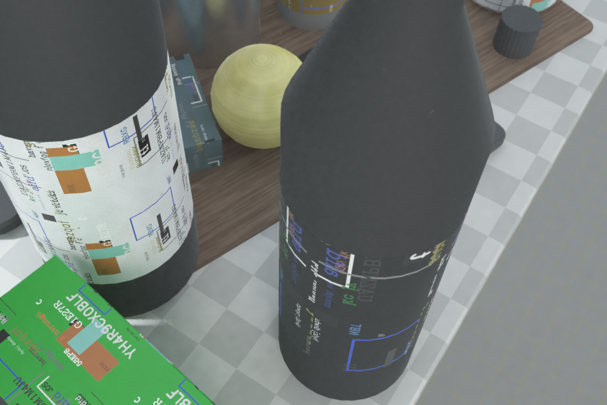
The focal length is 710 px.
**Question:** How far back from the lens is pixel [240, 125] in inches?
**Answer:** about 17.2 in

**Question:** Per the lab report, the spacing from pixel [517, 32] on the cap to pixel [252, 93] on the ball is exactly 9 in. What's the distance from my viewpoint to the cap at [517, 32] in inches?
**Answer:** about 21.8 in

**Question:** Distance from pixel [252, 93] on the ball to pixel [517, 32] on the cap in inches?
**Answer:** 9 in

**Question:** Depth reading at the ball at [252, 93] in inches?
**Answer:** about 18.1 in

